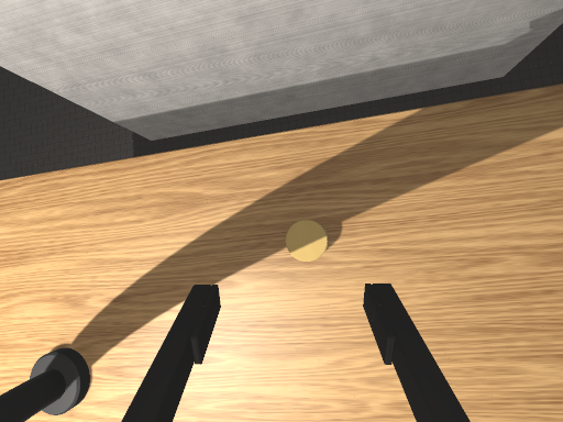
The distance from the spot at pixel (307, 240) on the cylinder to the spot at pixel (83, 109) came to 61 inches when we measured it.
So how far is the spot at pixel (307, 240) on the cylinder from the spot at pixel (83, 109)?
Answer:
It comes to 61 inches.
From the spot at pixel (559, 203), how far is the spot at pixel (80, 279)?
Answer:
It comes to 26.3 inches.
